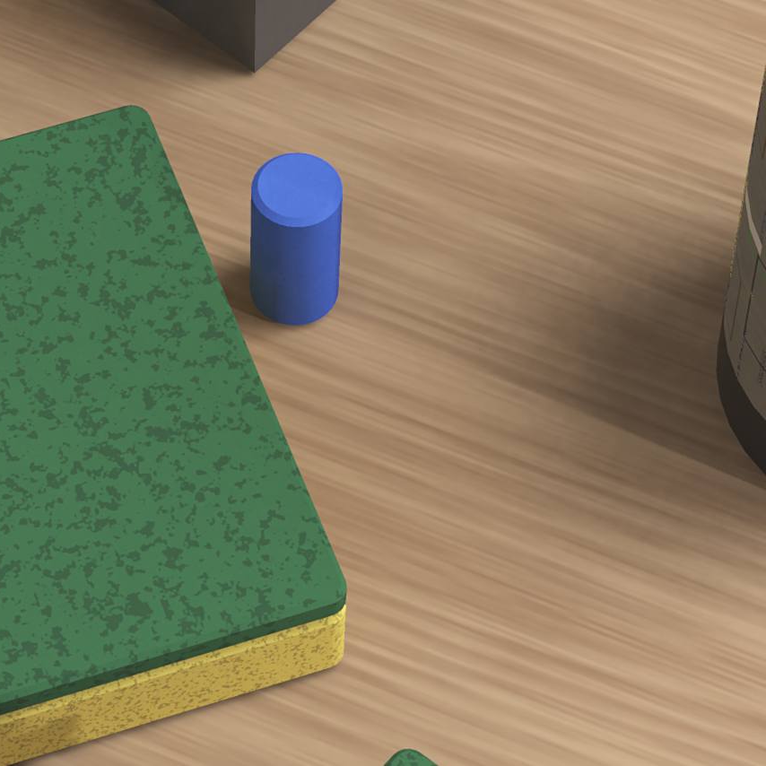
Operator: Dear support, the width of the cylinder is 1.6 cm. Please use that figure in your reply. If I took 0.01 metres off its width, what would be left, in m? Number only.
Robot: 0.006
